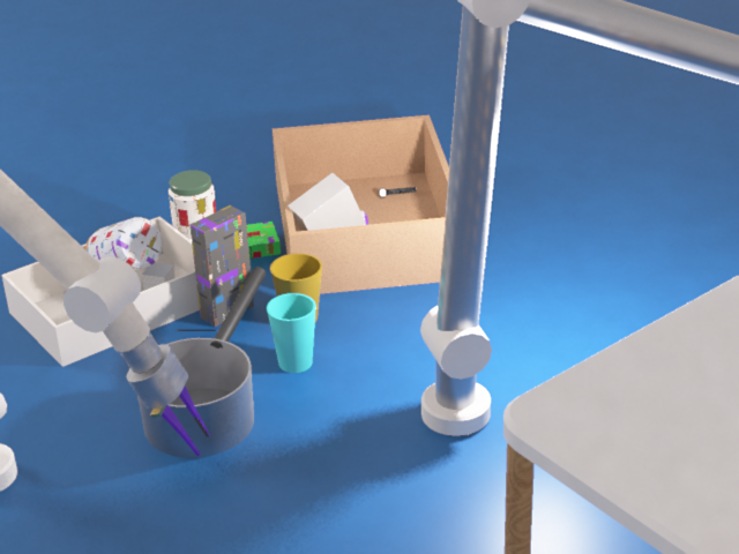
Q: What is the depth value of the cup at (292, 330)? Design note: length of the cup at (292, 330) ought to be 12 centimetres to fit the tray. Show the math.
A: Real size ≈ 12.3 cm
Opposite edges: (290, 293), (290, 372)
Size in the image = 372 - 293 = 79 px
Focal length ≈ 1410 px
Distance from the camera = focal length × real size / size in the image = 1410 × 12.3 / 79 = 219.5 cm
